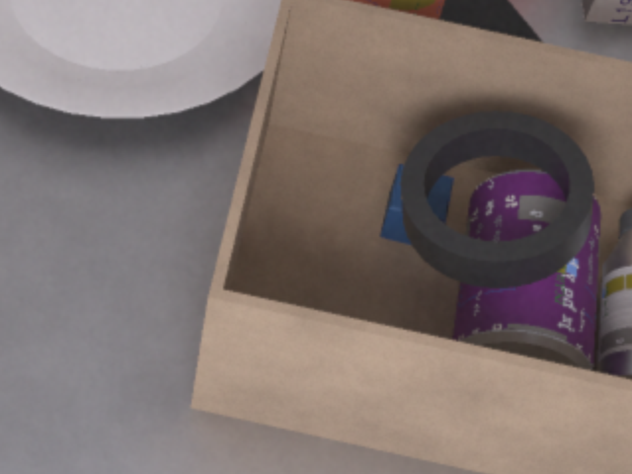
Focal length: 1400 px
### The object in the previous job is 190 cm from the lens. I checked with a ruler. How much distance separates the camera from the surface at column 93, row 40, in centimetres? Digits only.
86.6

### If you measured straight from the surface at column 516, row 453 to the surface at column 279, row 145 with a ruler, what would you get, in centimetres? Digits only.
23.8

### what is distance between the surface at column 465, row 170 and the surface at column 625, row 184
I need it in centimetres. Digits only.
9.6

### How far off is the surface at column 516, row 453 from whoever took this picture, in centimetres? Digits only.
72.7

